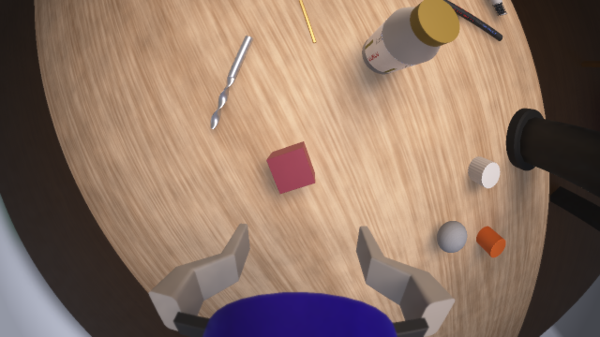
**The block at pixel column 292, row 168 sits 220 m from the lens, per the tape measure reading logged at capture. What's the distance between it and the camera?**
That 220 m doesn't fit this picture. I'd estimate 225 millimetres.

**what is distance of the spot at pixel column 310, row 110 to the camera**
245 millimetres

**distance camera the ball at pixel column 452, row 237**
241 millimetres

